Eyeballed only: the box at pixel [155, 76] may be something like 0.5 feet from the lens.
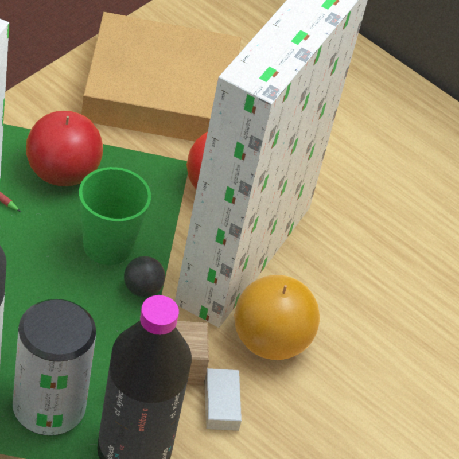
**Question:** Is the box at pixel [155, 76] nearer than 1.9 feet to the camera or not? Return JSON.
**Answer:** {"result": false}

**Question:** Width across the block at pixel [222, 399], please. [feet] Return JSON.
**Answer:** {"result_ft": 0.1}

